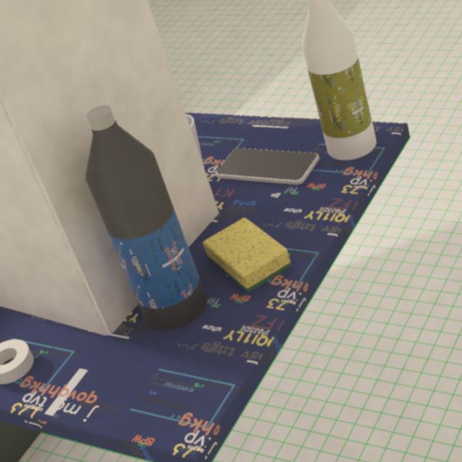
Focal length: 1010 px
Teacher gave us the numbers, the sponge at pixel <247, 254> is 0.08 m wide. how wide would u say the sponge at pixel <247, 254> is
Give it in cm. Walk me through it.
Real size ≈ 8.0 cm (your figure)
There's nothing to calculate: the width is 8.0 cm.
